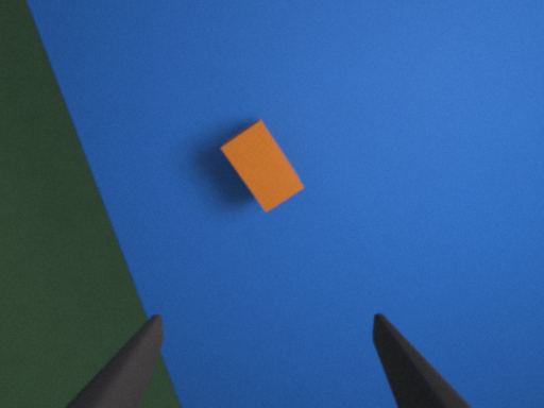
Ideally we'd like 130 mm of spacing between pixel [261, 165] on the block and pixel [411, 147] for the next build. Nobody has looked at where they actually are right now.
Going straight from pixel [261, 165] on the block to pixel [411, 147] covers 173 mm.
